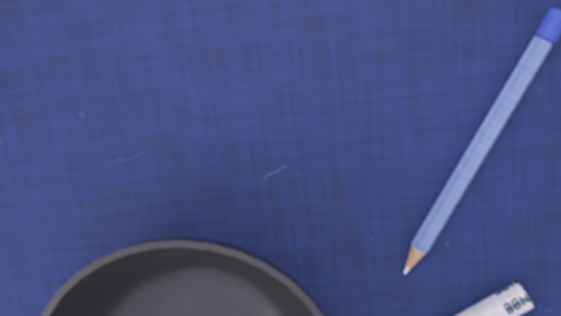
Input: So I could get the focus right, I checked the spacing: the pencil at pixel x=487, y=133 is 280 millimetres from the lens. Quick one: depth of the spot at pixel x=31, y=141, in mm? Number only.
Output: 304
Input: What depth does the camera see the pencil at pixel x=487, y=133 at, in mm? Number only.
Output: 280
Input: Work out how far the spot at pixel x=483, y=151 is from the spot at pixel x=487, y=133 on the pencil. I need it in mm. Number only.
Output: 9
